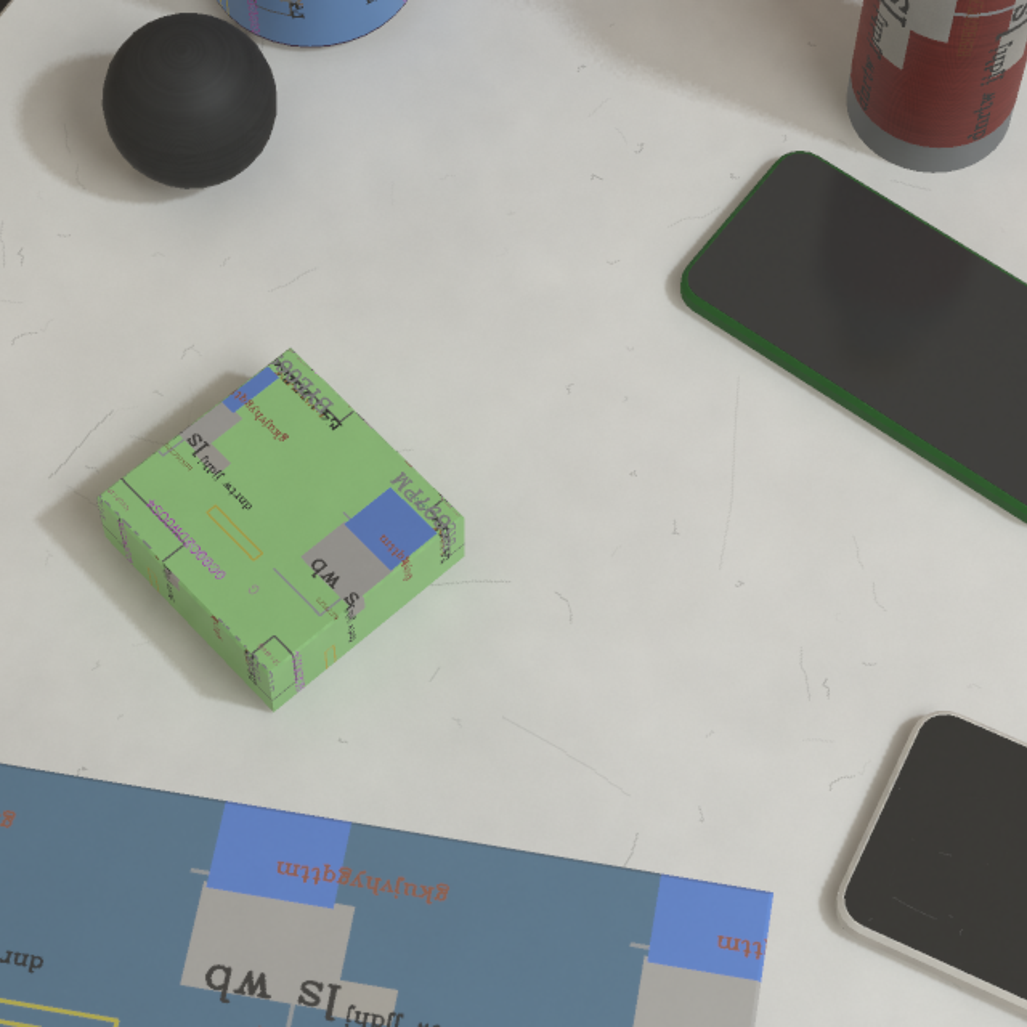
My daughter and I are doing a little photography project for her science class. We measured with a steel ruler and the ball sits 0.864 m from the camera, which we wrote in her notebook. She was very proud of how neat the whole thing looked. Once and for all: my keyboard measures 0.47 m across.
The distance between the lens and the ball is 0.864 m.
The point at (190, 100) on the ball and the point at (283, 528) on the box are 0.128 m apart.
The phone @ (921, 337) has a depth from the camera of 0.874 m.
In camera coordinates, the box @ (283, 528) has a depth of 0.827 m.
